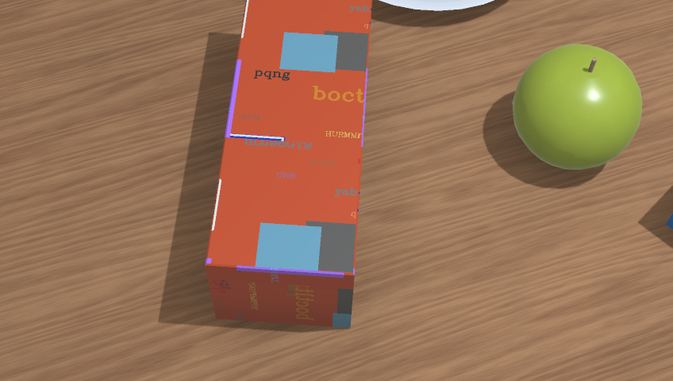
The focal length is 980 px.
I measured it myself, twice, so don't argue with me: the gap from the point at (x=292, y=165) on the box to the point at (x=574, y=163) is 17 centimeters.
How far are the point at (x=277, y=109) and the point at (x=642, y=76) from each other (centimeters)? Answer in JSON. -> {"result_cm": 25.7}
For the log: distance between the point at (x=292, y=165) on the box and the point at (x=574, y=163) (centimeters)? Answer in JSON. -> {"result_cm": 17}
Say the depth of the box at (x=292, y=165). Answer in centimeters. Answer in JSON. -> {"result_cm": 52.5}
